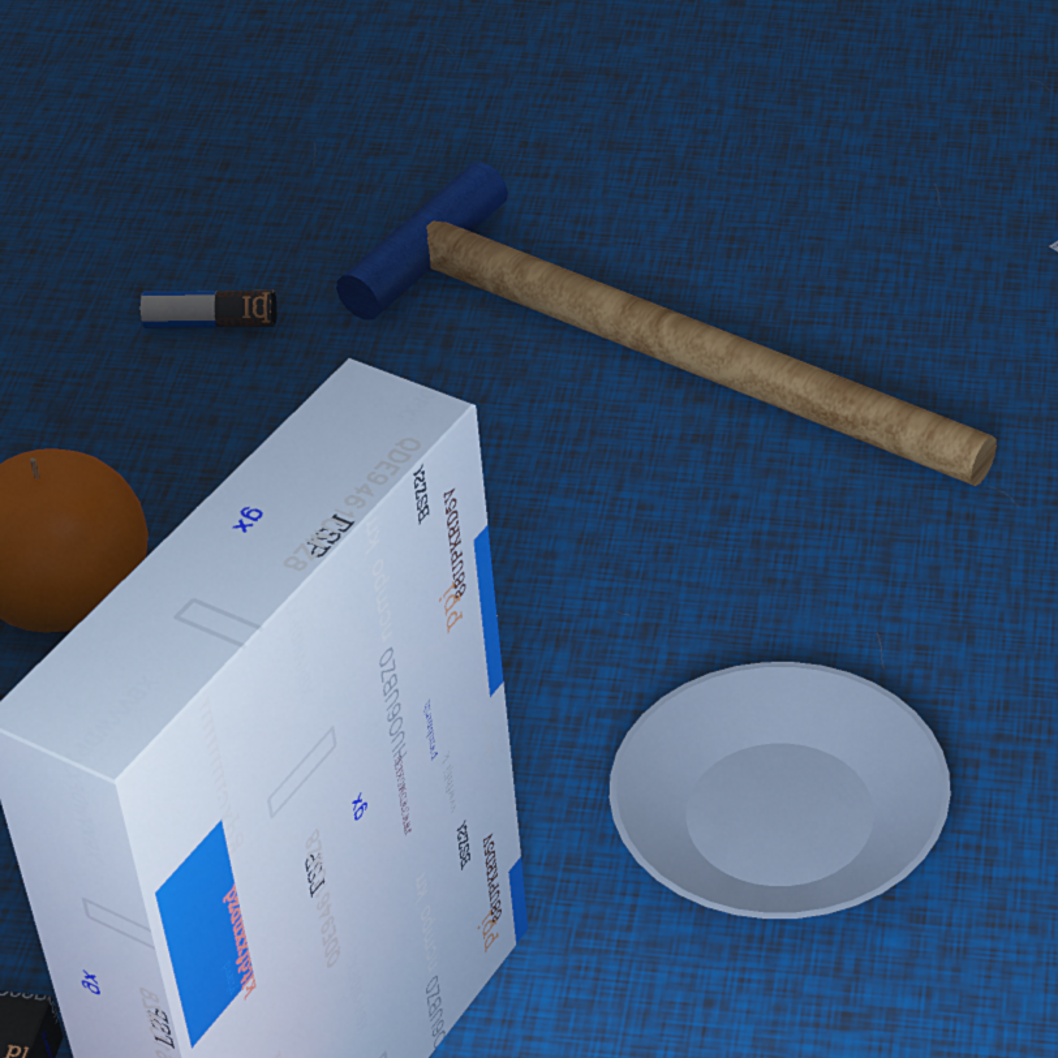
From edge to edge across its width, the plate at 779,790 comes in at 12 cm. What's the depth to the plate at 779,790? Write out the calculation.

Real size ≈ 12.0 cm (from the question)
Edges: (610, 790), (949, 790)
Size in pixels = 949 − 610 = 339 px
Focal length ≈ 2910 px
Distance from the camera = focal length × real size ÷ size in pixels = 2910 × 12.0 ÷ 339 = 103.0 cm
